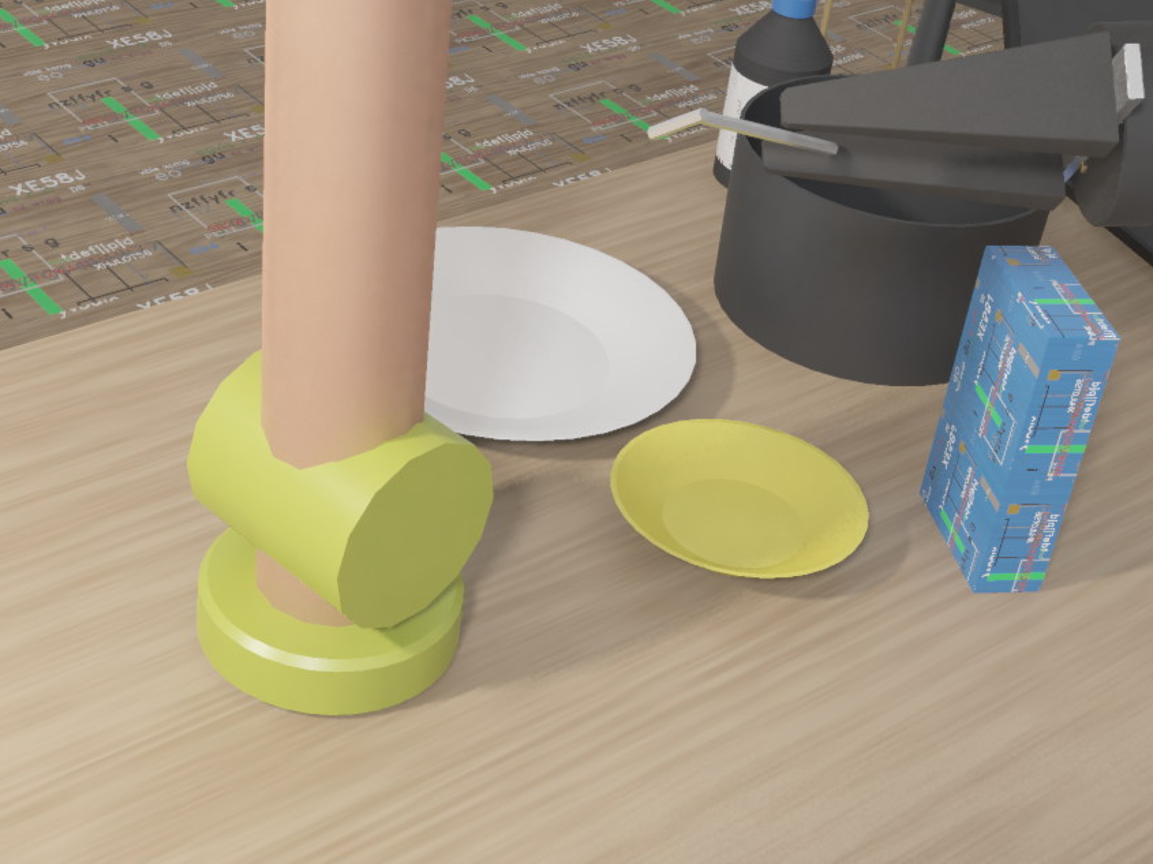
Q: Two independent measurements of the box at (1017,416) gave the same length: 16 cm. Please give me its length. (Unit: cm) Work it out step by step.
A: Physical span ≈ 16.0 cm (as stated)
No estimate is needed, so the answer is 16.0 cm.
